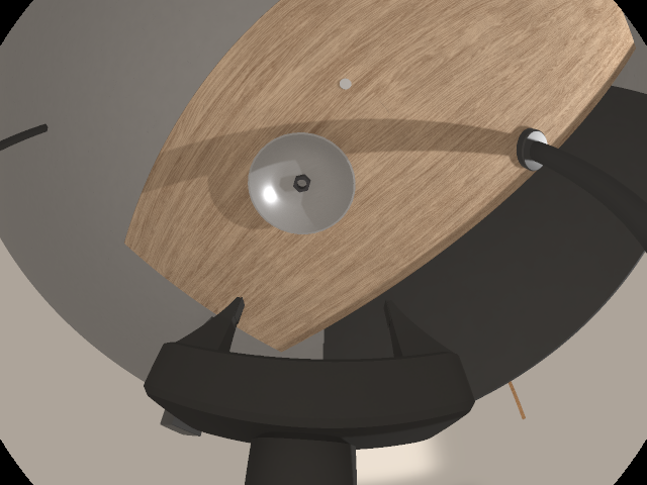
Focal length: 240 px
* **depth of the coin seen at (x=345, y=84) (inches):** 11.9
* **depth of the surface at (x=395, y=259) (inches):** 18.7
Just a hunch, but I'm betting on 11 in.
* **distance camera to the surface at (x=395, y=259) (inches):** 18.7
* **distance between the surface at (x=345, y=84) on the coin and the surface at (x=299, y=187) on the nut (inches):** 7.3
